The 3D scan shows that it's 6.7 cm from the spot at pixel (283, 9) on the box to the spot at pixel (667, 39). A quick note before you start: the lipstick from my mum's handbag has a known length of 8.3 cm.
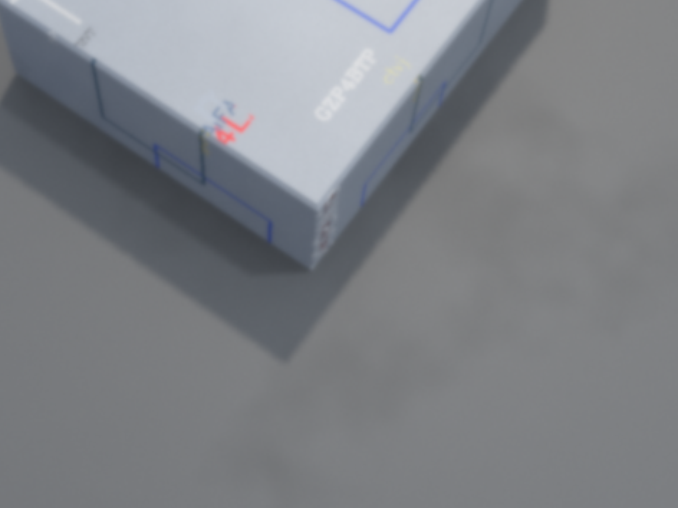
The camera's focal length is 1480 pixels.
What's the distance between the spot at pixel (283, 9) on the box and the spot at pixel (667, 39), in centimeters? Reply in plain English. According to the information above, 6.7 cm.
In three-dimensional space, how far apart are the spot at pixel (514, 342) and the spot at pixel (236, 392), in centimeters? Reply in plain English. I get 4.2 cm.
